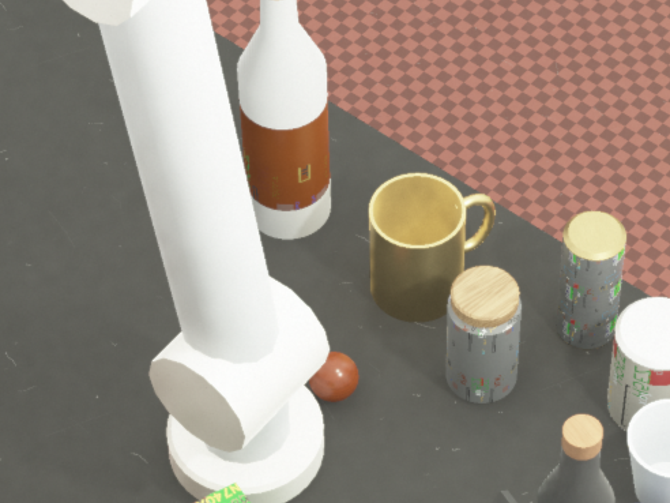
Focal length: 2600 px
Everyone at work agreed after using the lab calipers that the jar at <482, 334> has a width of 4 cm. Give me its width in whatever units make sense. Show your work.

Actual size ≈ 4.0 cm (your figure)
No estimate is needed, so the answer is 4.0 cm.
